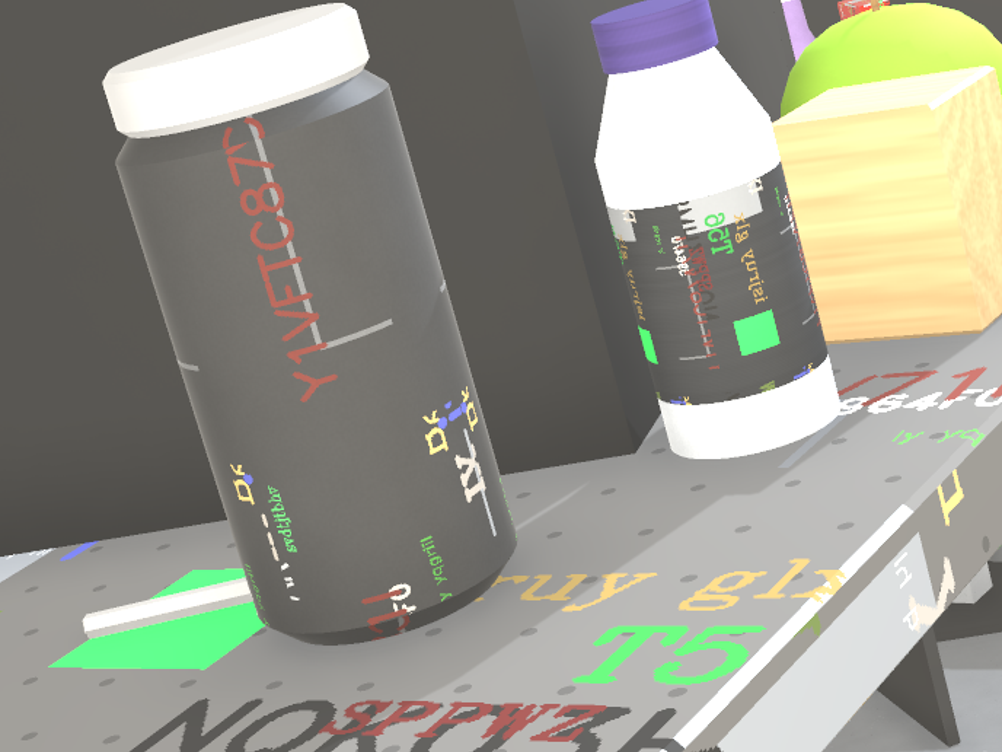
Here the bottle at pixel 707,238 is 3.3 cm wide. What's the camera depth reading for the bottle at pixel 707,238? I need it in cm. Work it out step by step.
Actual span ≈ 3.3 cm (as stated)
Opposite edges: (618, 247), (791, 204)
Span in the image = √((791 − 618)² + (247 − 204)²) = 178 px
Focal length ≈ 2290 px
Depth = focal length × actual span ÷ span in the image = 2290 × 3.3 ÷ 178 = 42.5 cm
